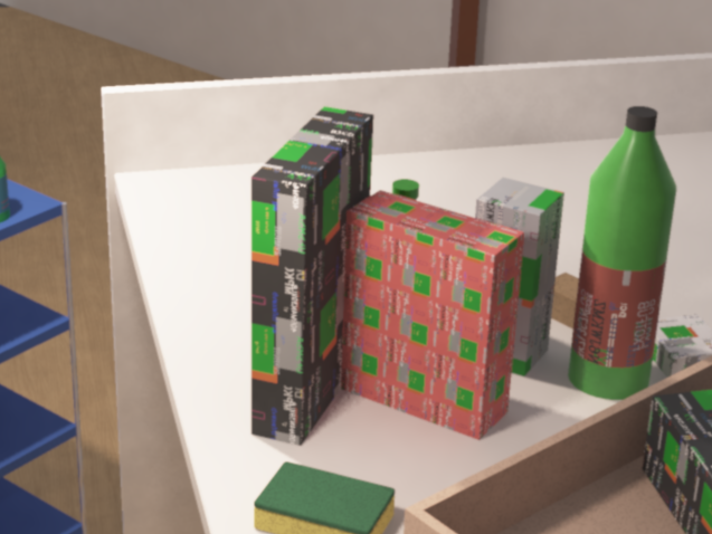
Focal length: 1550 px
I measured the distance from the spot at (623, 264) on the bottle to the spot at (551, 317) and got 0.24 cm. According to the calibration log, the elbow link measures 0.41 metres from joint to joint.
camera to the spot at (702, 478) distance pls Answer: around 1.39 metres
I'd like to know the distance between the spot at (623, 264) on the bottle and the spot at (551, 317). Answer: 0.24 cm can't be right. It looks like about 0.24 metres.
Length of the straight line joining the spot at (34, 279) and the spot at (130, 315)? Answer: around 1.64 metres
